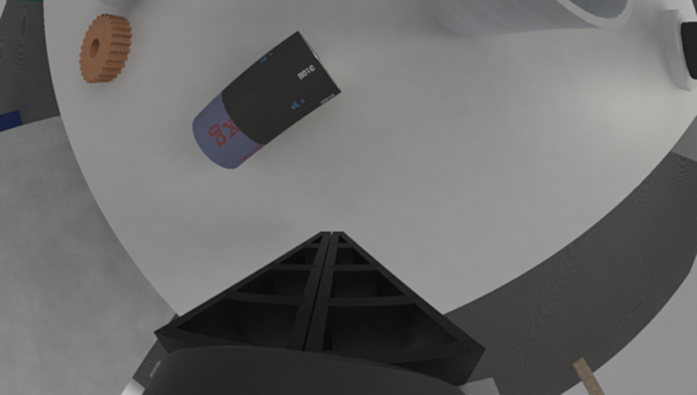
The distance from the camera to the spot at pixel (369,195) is 13.3 cm.
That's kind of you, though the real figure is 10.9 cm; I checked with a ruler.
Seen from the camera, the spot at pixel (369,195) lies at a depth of 10.9 cm.
